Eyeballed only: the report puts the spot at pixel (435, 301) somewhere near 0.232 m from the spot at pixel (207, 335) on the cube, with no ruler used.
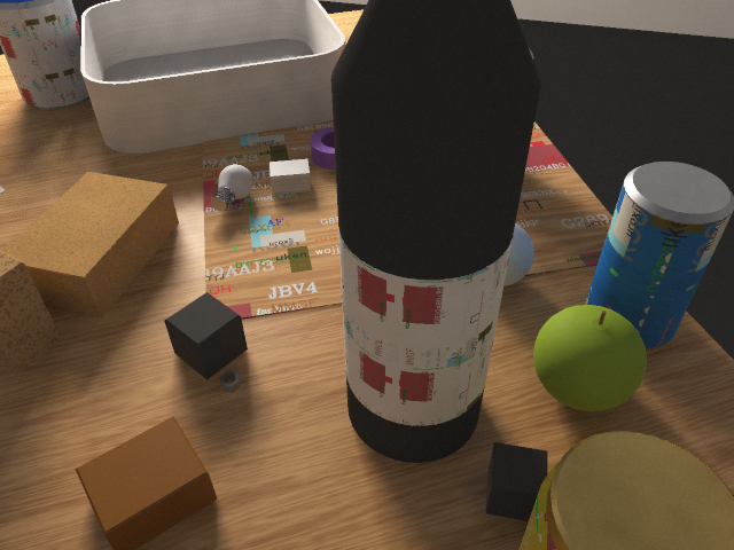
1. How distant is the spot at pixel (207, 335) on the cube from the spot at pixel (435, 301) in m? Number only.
0.19
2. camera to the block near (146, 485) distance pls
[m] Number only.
0.348
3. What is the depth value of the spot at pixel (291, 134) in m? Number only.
0.686
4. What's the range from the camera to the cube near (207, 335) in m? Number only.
0.422
